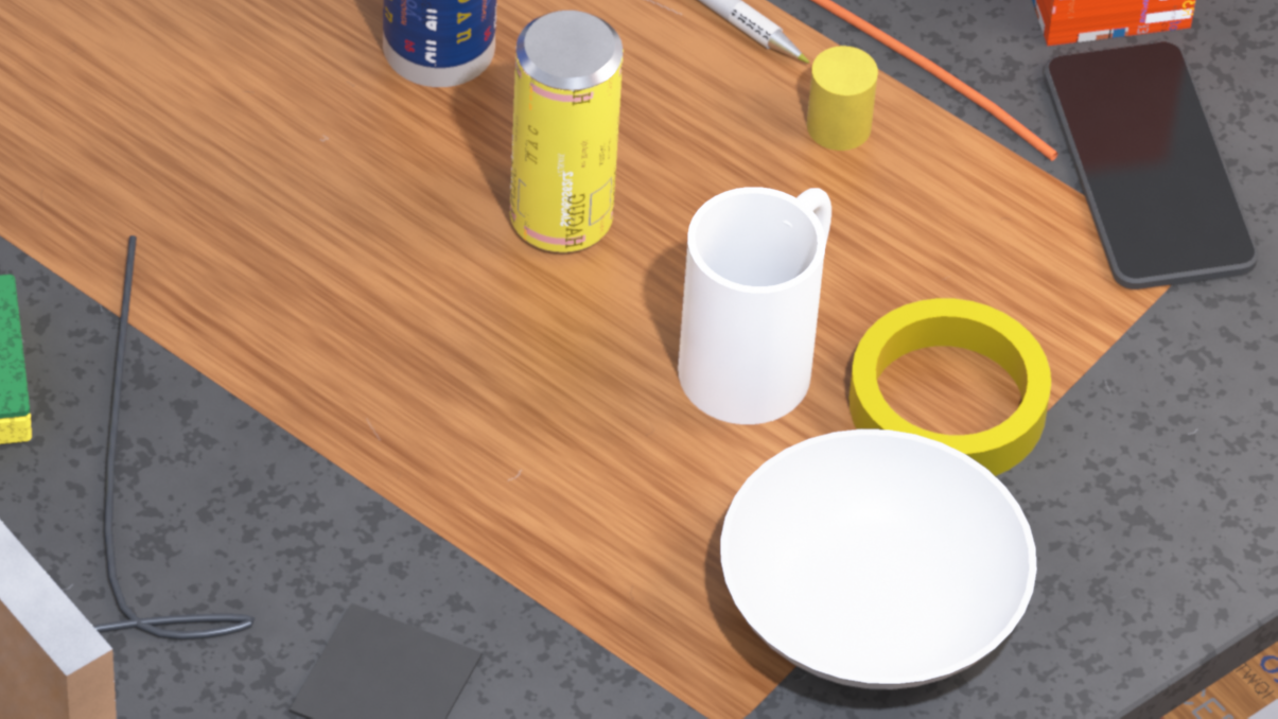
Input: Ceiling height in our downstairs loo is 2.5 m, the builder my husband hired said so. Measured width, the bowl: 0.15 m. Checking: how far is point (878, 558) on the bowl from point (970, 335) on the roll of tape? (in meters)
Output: About 0.14 m.
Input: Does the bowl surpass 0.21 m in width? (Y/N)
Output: N.
